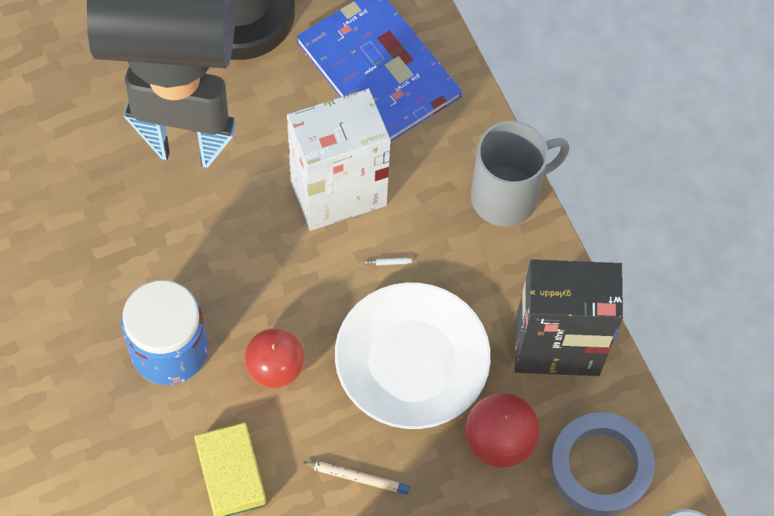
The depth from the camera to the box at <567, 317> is 1.82 m.
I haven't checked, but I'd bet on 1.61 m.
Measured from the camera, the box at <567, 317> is 1.82 m away.
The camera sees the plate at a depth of 1.98 m.
